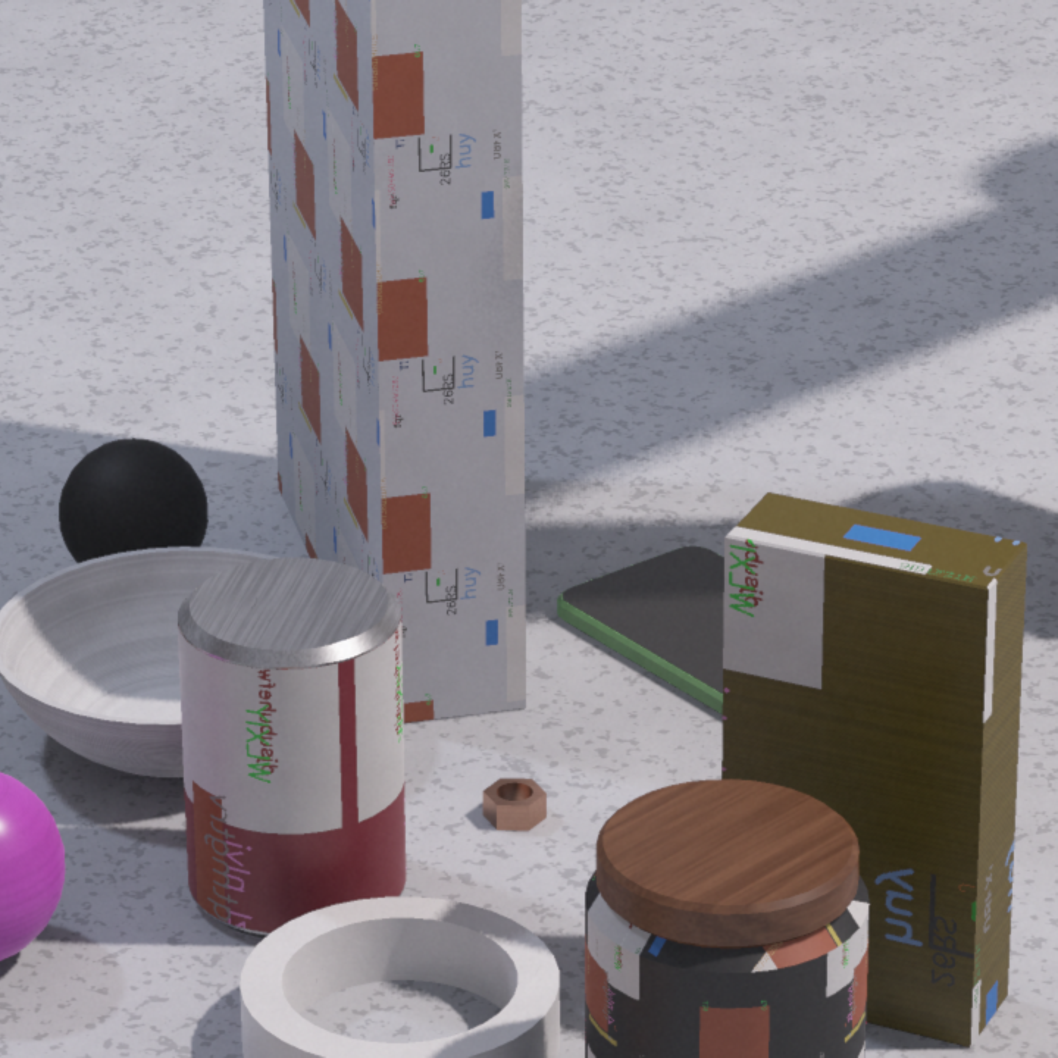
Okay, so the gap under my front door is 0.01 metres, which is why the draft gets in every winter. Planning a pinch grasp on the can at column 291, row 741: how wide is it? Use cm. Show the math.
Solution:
Depth ~ 168.4 cm
Endpoints: (182, 751), (402, 742)
Span in pixels = sqrt((402 - 182)**2 + (751 - 742)**2) = 220 px
Focal length ~ 5080 px
Physical span = depth * span in pixels / focal length = 168.4 * 220 / 5080 = 7.3 cm
